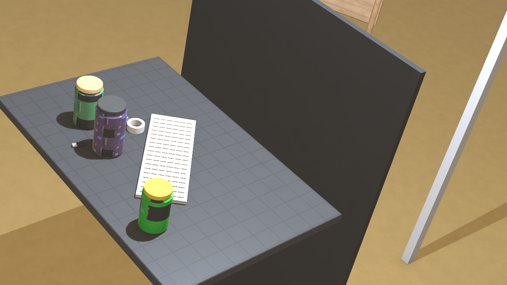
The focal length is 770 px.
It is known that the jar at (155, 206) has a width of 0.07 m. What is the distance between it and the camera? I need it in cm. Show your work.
Actual span = 7.0 cm (as stated)
Edges: (140, 203), (170, 208)
Span in the image = √((170 - 140)² + (208 - 203)²) = 30 px
Distance from the camera = focal length × actual span / span in the image = 770 × 7.0 / 30 = 179.7 cm
